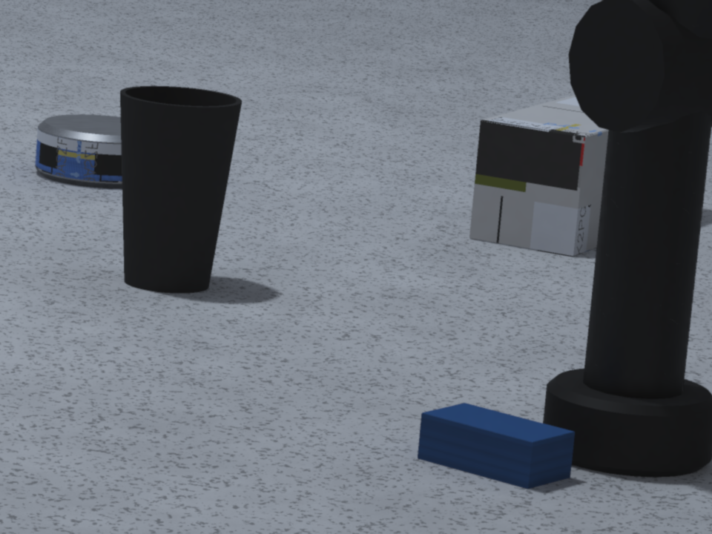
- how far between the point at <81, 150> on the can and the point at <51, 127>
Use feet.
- Straight-line distance, the point at <81, 150> on the can to the point at <51, 127>: 0.1ft.
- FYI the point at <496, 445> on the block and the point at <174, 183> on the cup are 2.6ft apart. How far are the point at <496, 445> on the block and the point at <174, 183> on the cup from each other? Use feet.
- The direct distance between the point at <496, 445> on the block and the point at <174, 183> on the cup works out to 2.6ft.
